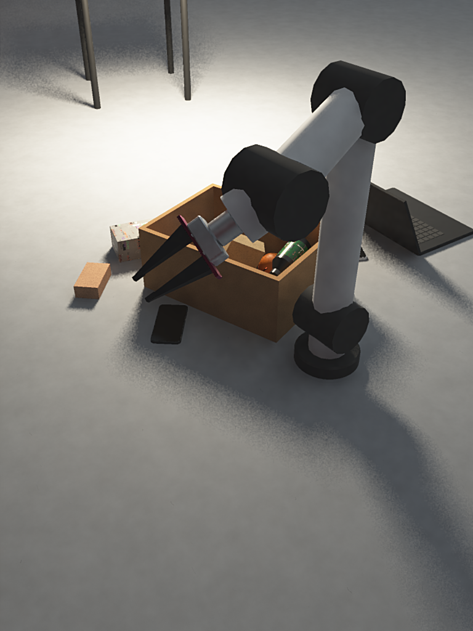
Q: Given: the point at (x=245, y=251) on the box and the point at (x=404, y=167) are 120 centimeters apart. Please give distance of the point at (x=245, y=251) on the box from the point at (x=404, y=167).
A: 120 centimeters
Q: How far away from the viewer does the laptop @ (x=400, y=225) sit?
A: 233.9 centimeters
